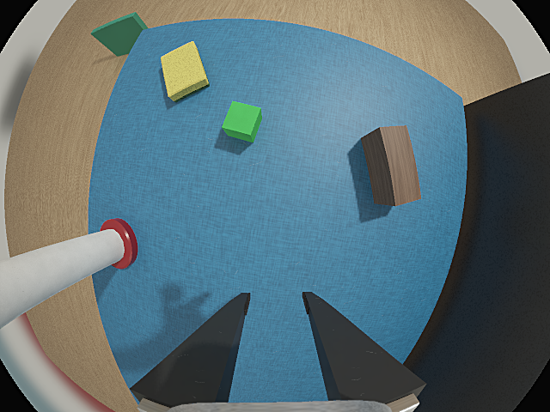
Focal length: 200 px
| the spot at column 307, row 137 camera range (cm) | 27 |
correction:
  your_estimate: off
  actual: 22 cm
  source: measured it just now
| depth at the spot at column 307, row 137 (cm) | 22 |
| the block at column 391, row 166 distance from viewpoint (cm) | 18 |
